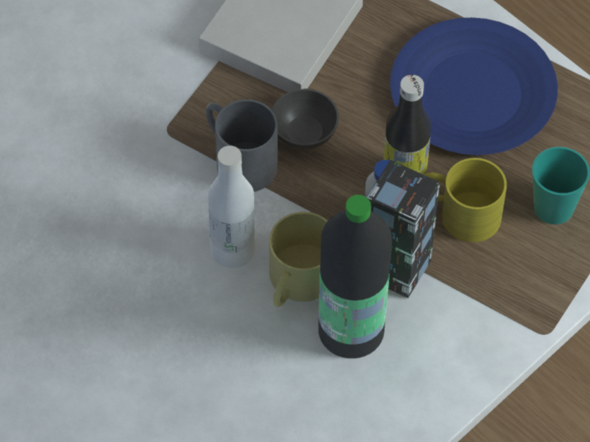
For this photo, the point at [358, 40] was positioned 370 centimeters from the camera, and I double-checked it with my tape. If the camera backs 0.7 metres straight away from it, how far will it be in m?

4.4 metres

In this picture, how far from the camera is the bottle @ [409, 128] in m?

3.39 metres

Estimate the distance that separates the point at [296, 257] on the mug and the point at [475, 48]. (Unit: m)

0.49 metres

